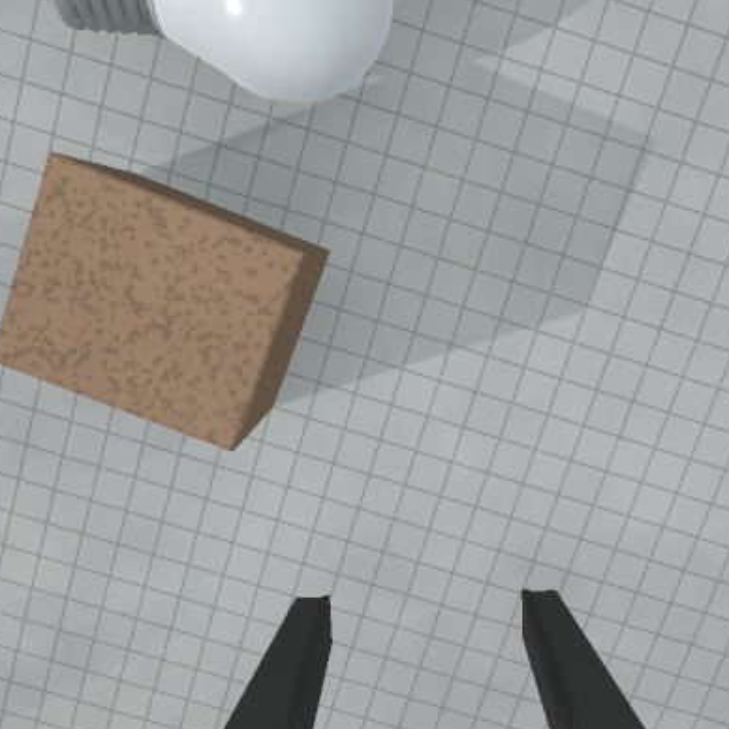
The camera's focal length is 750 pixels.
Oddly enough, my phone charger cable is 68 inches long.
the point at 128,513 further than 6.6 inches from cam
Yes
